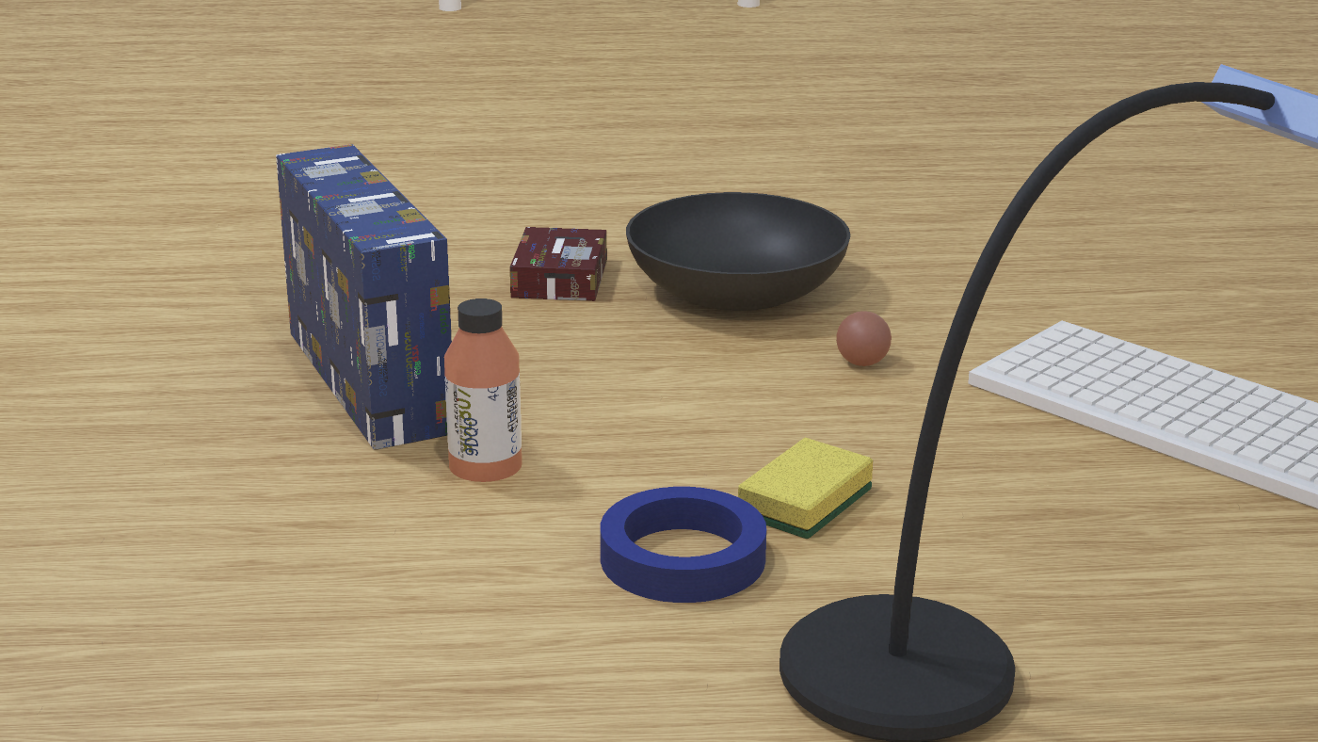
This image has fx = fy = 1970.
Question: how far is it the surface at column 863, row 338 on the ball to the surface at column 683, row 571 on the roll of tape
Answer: 1.2 feet

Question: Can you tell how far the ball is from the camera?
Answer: 5 feet

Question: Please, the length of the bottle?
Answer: 0.4 feet

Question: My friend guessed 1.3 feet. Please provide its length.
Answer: 0.4 feet

